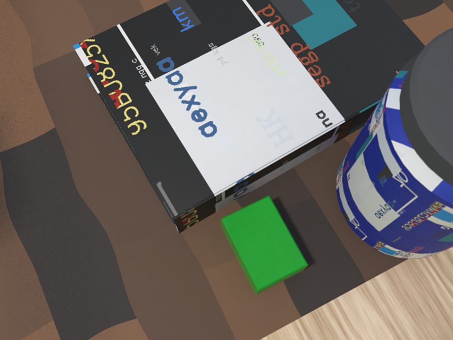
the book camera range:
27.4 centimeters.
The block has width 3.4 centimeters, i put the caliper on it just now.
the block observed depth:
26.8 centimeters.
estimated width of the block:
3.4 centimeters.
